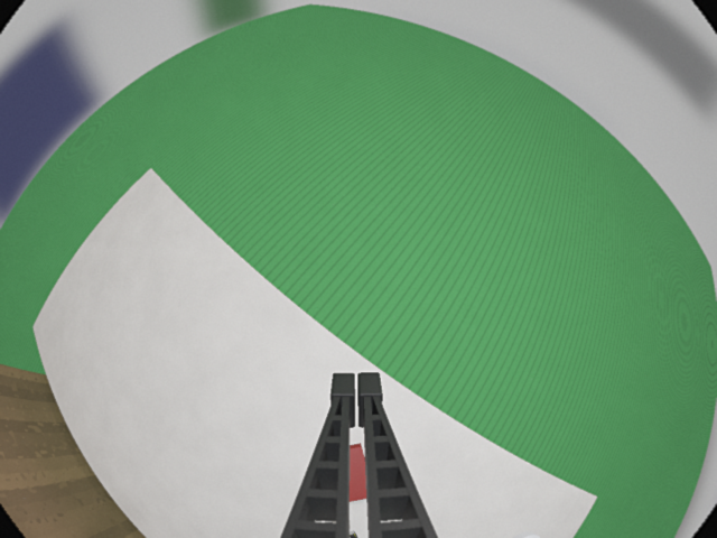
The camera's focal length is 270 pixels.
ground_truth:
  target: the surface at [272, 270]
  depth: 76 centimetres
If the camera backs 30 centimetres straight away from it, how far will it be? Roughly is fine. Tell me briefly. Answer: Going by the figure you gave, it's 106 centimetres.
